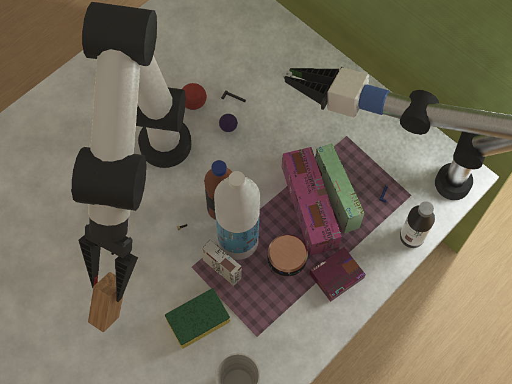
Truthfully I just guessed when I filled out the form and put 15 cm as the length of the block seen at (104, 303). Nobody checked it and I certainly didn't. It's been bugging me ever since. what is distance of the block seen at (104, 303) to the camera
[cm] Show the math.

Physical size: about 11.3 cm
Endpoints: (101, 331), (111, 272)
Size in the image = sqrt((111 - 101)^2 + (331 - 272)^2) = 60 px
Focal length: about 810 px
Depth = focal length * physical size / size in the image = 810 * 11.3 / 60 = 152.6 cm
